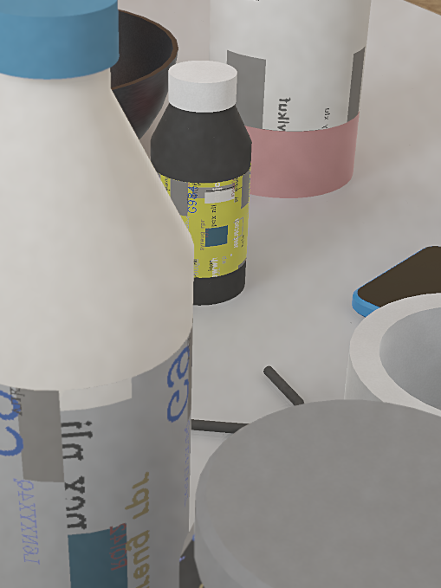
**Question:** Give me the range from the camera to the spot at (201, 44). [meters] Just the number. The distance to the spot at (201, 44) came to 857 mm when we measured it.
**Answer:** 0.857

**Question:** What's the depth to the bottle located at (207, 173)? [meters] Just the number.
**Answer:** 0.48

